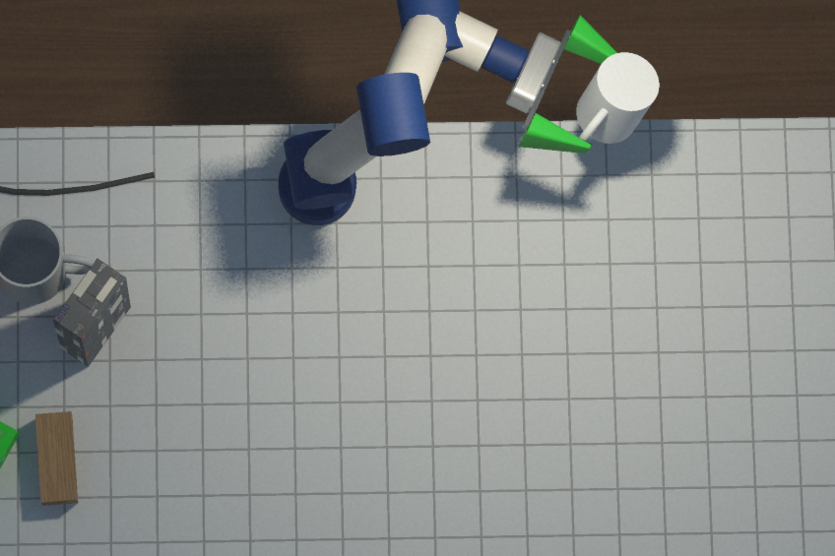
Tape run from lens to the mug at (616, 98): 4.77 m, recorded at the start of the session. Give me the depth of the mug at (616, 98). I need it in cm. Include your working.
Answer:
Distance from the camera = 477.0 cm (from the question)
Answer: 477.0 cm
